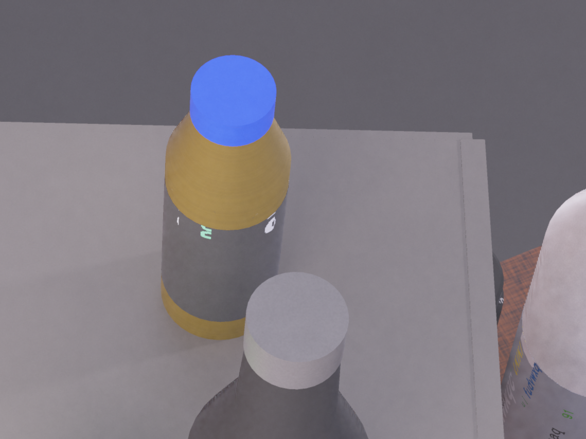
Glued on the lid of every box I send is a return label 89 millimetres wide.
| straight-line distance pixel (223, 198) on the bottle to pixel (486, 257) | 155 millimetres |
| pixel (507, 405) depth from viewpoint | 1392 millimetres |
